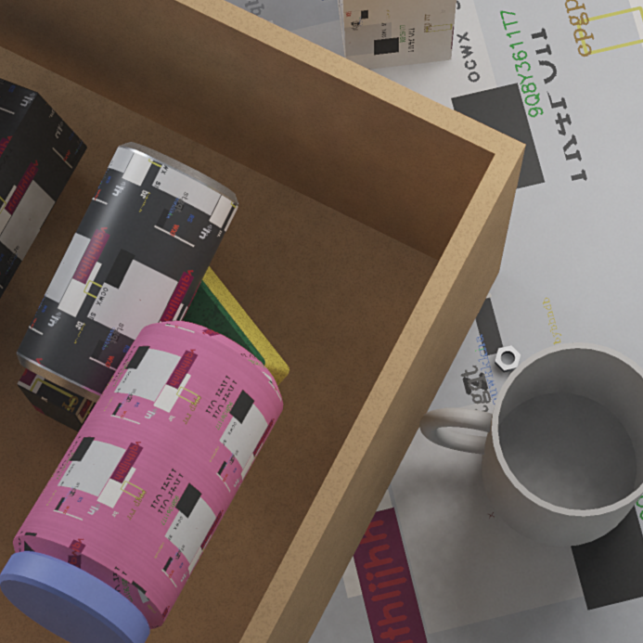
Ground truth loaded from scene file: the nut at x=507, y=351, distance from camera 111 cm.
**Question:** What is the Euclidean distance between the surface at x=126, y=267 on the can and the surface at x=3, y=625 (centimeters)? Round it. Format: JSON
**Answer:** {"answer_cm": 25}

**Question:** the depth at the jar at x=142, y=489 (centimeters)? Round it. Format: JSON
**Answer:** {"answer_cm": 87}

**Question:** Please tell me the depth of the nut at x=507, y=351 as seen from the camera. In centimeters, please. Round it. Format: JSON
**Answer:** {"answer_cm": 111}

